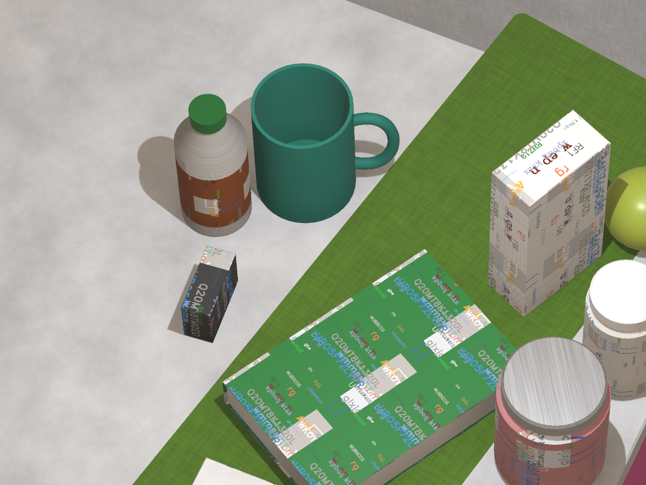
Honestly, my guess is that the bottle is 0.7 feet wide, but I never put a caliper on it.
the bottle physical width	0.2 feet.
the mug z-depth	9.4 feet.
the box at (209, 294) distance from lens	9 feet.
